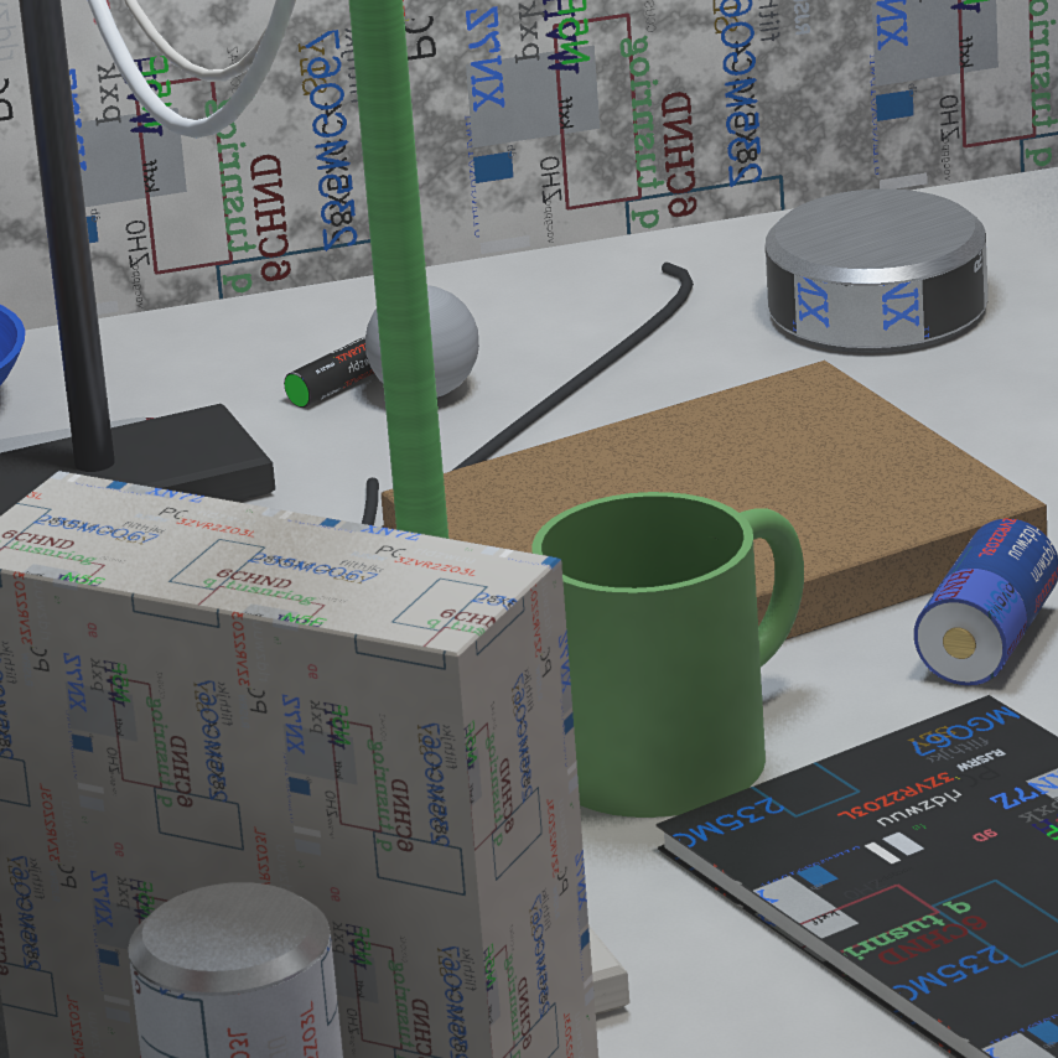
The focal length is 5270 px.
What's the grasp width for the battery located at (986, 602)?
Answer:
~3 cm.
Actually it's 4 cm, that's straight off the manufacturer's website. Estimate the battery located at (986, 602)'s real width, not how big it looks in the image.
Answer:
4 cm.
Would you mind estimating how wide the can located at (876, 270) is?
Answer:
~10 cm.
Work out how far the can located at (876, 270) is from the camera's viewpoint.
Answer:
~246 cm.
